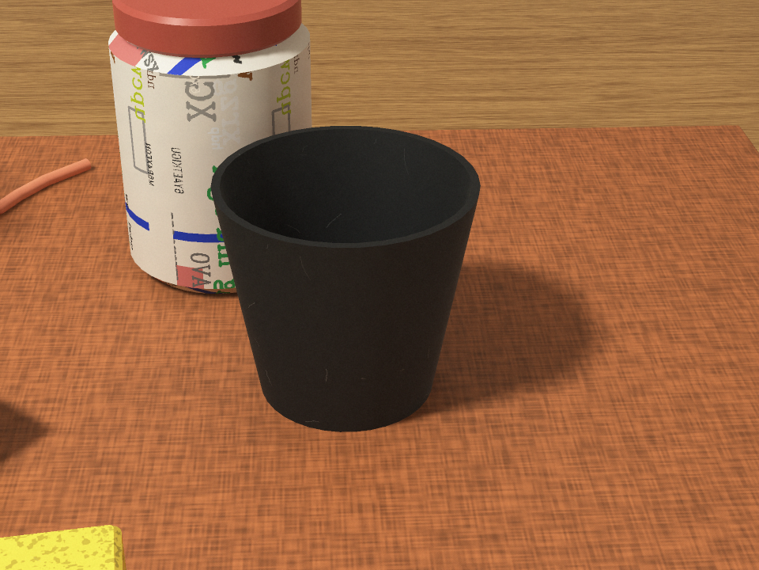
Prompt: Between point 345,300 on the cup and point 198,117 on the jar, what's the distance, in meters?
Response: about 0.114 metres

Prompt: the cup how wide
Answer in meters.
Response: about 0.08 metres

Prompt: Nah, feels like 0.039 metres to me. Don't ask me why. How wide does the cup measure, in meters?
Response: about 0.08 metres

